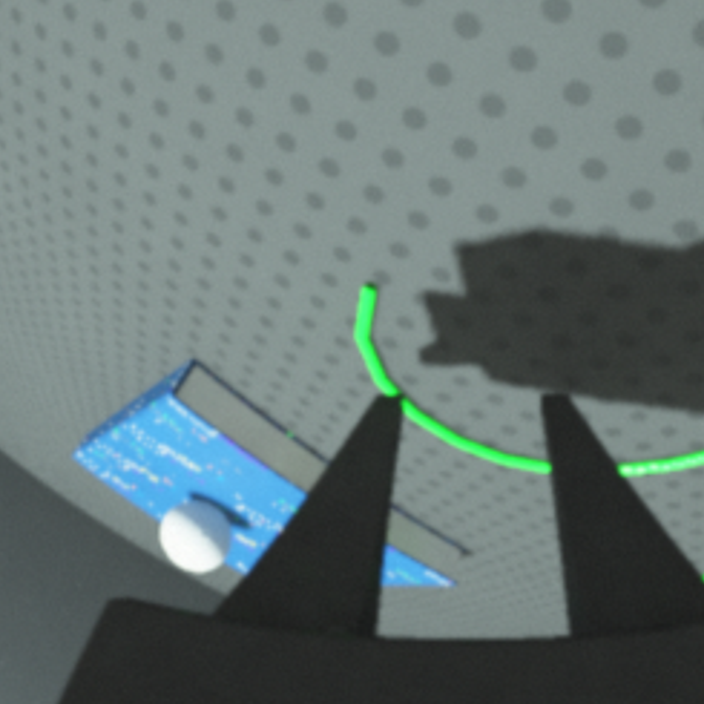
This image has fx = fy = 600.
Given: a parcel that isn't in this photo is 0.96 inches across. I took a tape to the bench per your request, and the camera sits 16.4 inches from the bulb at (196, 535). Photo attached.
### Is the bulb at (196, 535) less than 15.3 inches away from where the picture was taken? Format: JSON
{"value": false}

